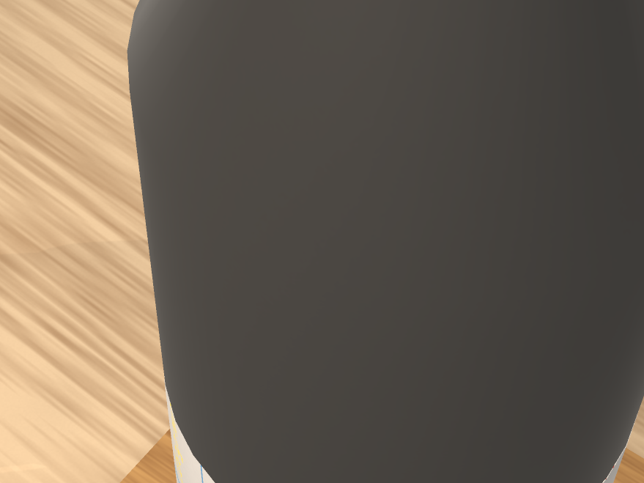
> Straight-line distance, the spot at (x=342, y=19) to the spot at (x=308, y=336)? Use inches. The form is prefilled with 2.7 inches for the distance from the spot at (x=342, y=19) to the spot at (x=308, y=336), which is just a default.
1.8 inches.
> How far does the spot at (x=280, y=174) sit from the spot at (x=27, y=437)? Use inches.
10.9 inches.
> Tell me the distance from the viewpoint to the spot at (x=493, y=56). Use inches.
6.9 inches.
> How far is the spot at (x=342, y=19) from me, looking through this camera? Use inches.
7 inches.
